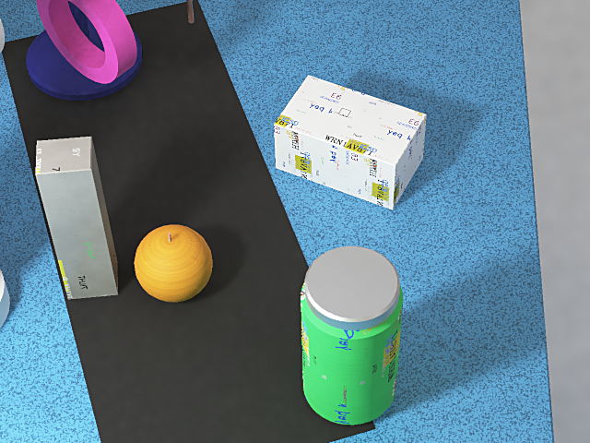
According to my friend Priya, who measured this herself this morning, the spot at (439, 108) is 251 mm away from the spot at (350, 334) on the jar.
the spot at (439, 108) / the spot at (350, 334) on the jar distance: 251 mm
